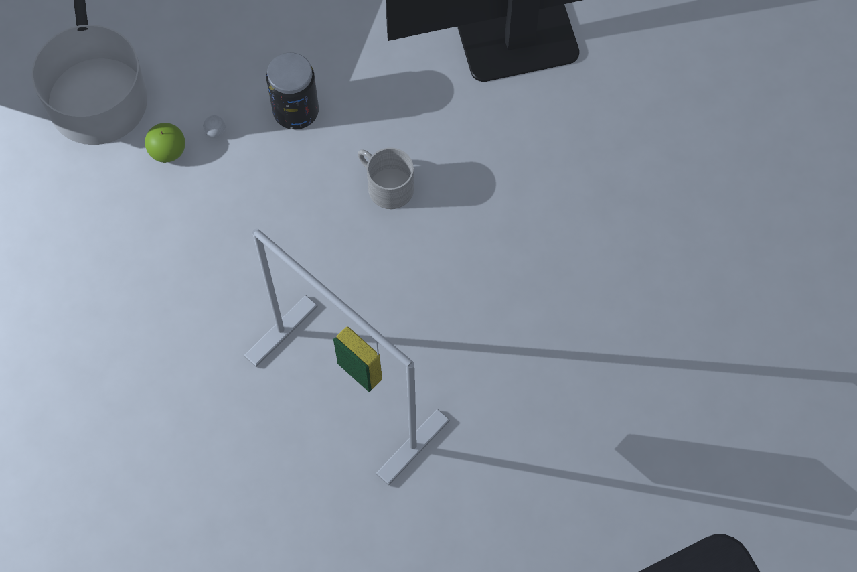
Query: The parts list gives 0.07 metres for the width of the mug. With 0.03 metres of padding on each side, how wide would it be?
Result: 0.13 metres.
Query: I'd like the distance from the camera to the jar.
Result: 2.21 metres.
